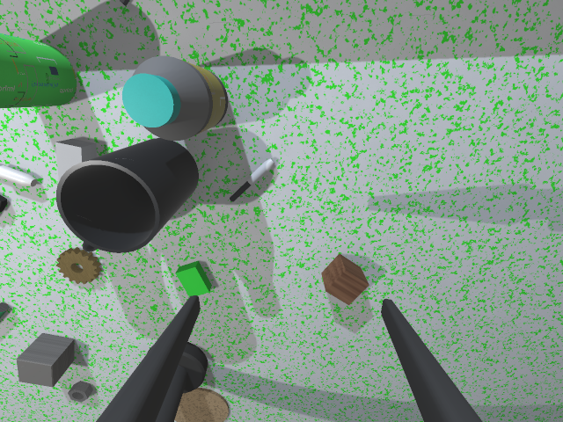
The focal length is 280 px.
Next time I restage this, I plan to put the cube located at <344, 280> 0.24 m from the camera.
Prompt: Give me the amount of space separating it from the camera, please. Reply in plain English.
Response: The cube located at <344, 280> is at a depth of 0.311 m.

